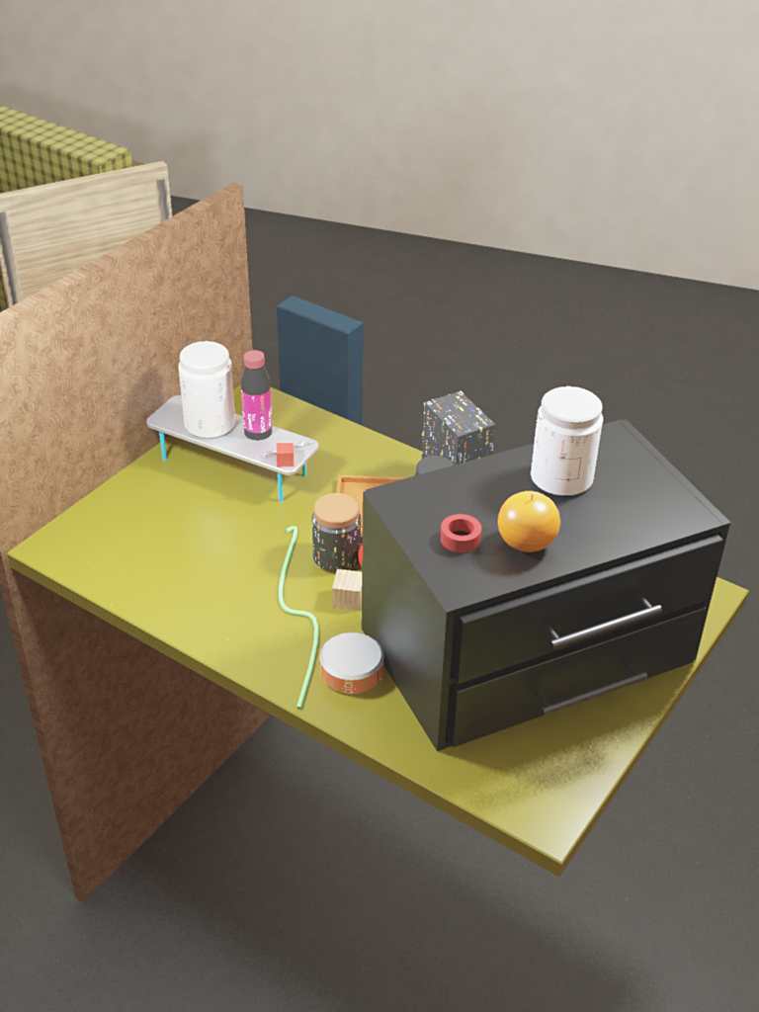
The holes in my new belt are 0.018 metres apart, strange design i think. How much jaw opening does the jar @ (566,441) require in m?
0.07
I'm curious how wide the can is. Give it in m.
0.08
